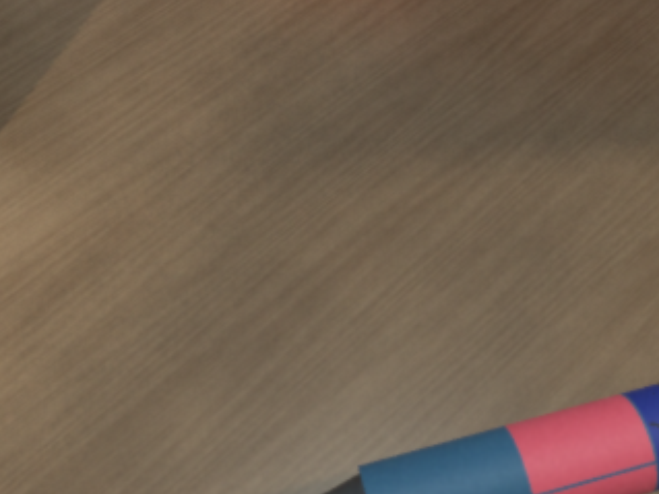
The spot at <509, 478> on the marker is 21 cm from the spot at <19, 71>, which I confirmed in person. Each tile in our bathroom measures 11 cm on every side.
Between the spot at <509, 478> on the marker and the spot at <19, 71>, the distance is 21 cm.
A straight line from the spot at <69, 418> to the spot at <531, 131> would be 16.1 cm long.
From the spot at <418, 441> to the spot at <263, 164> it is 10 cm.
